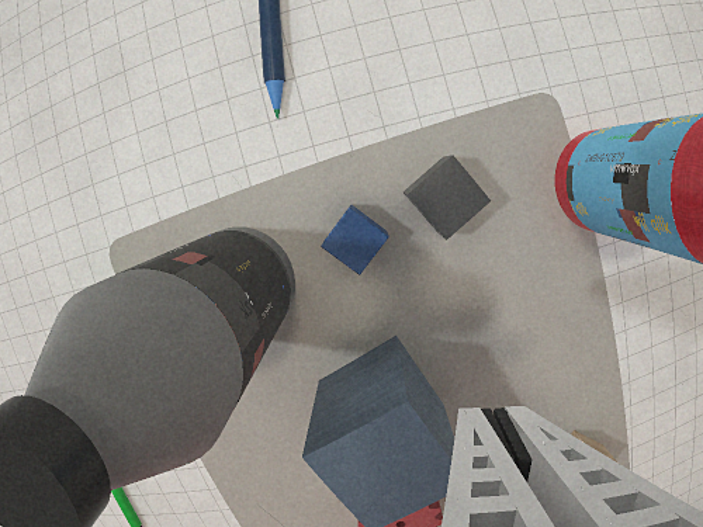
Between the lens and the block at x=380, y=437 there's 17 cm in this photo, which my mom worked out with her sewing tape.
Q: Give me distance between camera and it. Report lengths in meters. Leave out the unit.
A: 0.17
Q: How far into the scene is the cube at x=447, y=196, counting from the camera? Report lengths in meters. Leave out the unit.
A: 0.197
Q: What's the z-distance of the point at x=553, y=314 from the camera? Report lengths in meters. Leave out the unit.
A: 0.233
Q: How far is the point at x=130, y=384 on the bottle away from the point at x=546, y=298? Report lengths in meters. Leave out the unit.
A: 0.206
